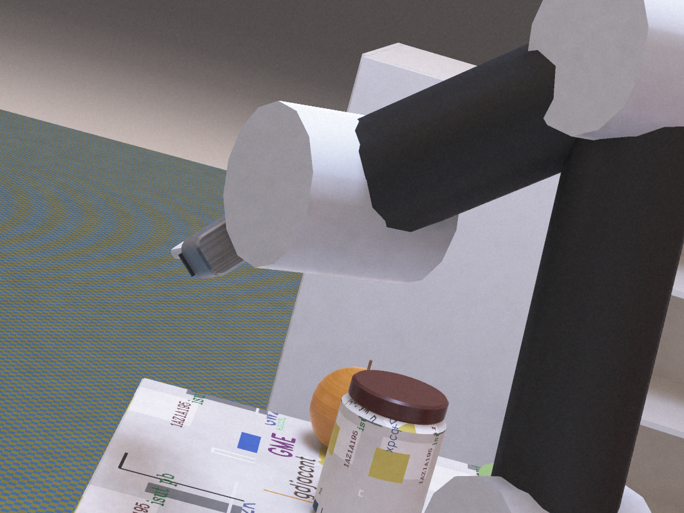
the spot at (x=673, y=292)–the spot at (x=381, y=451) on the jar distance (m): 1.023
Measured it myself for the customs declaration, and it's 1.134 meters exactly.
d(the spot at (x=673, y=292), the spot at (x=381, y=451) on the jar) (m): 1.134
